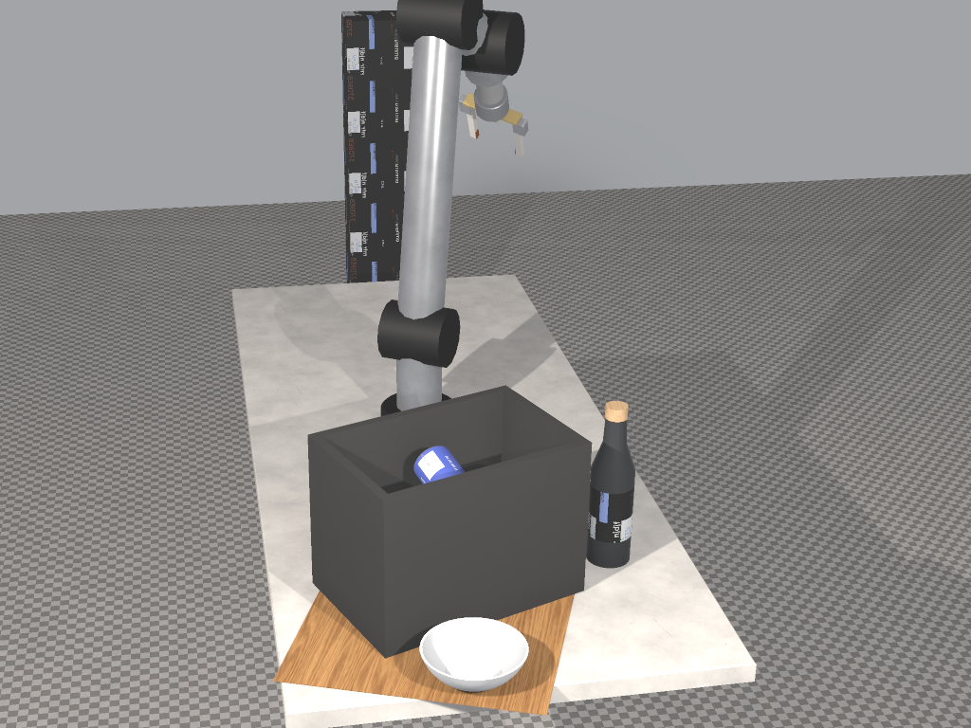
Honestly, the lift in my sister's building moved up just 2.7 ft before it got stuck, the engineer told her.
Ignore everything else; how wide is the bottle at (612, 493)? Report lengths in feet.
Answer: Probably around 0.2 ft.
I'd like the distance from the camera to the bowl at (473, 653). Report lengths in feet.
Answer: 6 ft.
